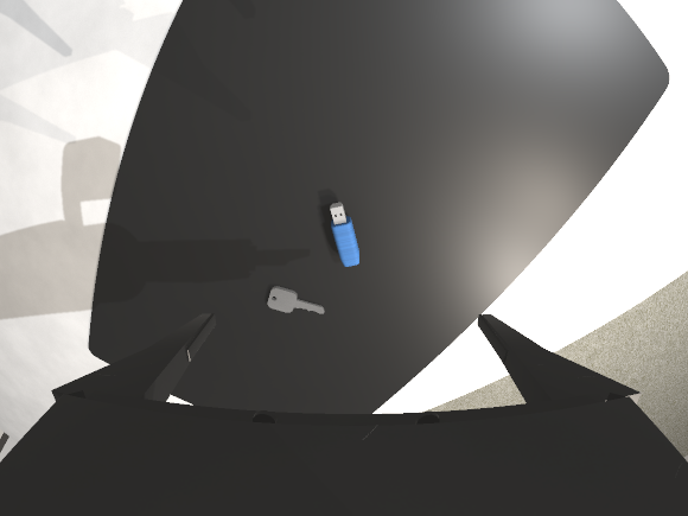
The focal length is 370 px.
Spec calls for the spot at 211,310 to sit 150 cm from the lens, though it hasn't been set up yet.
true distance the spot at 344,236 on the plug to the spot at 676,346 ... 220.3 cm
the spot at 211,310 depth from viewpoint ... 29.5 cm
